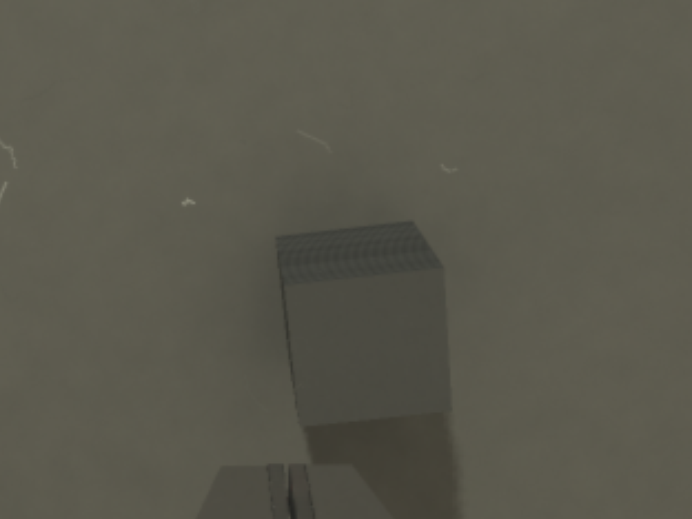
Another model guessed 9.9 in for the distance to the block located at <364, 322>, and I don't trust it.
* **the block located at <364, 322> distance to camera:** 7.5 in
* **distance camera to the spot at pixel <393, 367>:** 7.7 in
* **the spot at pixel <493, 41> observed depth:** 8.2 in
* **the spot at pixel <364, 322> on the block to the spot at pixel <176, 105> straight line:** 2.5 in
